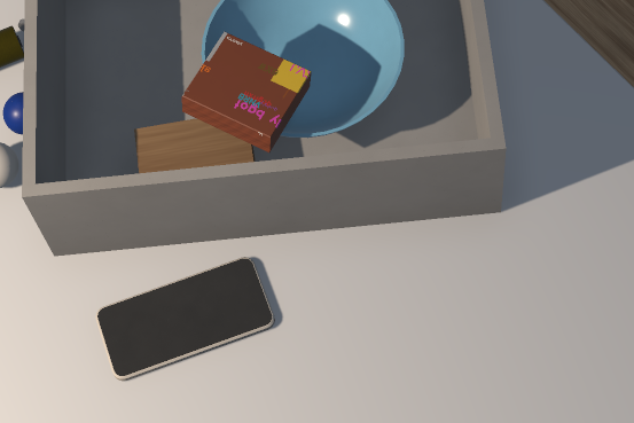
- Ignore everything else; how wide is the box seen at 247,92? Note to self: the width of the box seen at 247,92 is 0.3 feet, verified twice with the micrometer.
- 0.3 feet.
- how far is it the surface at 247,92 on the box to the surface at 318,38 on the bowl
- 0.5 feet.
